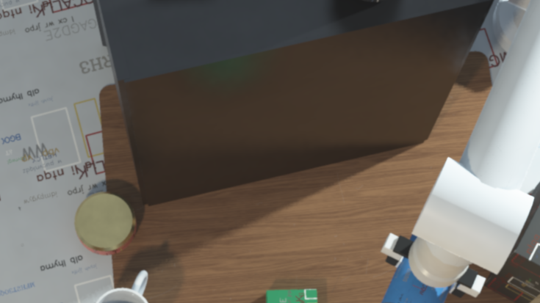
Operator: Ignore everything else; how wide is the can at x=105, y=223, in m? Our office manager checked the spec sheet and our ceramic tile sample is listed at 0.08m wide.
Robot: Probably around 0.08m.
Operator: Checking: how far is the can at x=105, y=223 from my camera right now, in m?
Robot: Somewhere near 2.09m.
